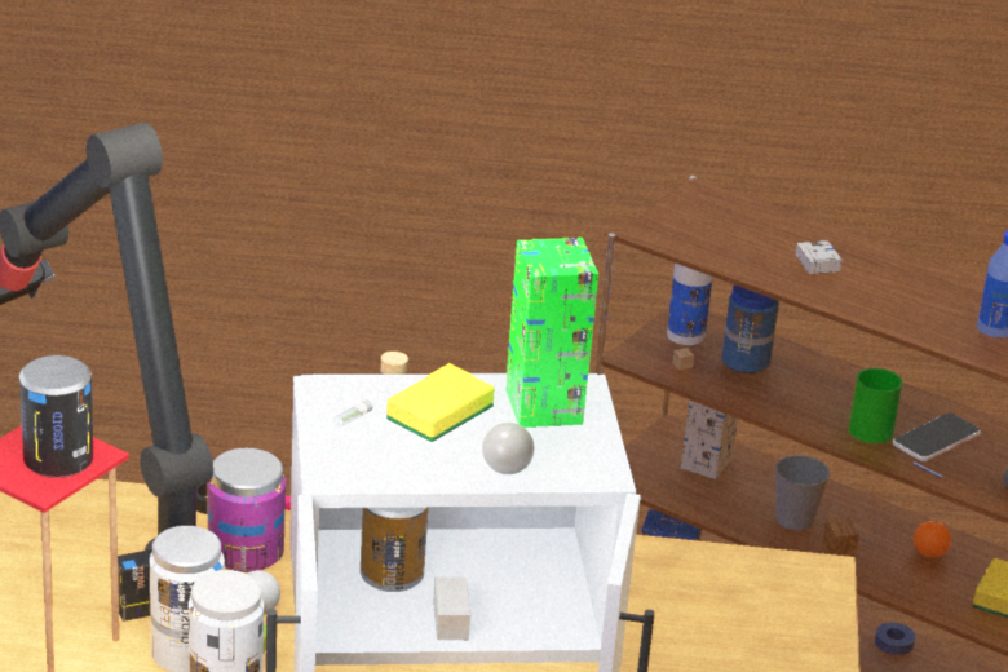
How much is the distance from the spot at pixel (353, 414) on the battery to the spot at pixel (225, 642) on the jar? 0.3 m.
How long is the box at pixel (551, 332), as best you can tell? 0.21 m.
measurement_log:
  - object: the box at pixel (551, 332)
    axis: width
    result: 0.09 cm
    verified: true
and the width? About 0.09 m, going by the photo. Is 0.09 cm a typo?
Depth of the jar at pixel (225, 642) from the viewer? 2.75 m.
